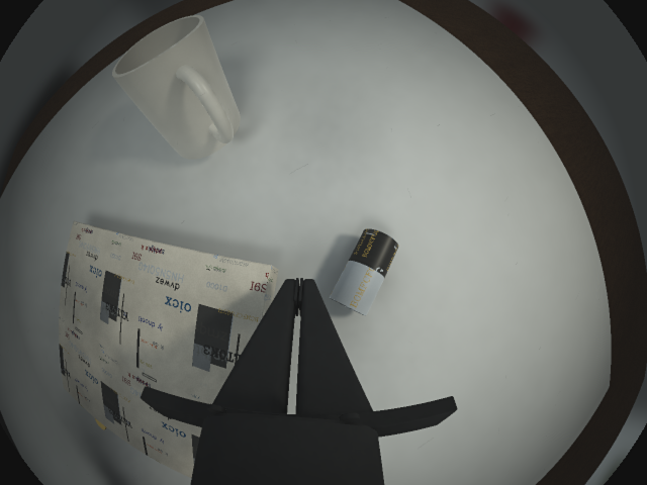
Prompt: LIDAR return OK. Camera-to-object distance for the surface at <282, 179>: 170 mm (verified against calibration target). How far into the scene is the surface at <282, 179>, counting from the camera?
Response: 170 mm

